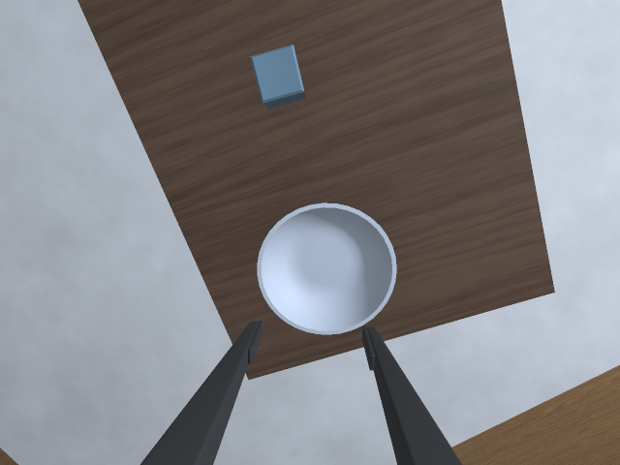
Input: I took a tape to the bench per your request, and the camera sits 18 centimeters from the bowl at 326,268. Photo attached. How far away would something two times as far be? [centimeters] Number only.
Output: 36
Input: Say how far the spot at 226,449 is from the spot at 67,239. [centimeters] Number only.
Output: 17.2
